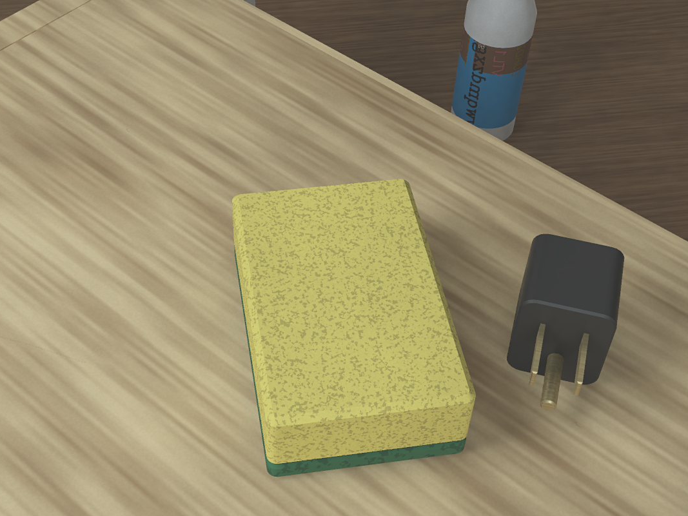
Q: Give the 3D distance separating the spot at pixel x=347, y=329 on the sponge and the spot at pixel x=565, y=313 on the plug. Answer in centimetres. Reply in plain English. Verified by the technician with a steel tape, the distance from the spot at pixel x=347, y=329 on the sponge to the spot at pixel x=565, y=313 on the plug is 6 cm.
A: 6 centimeters
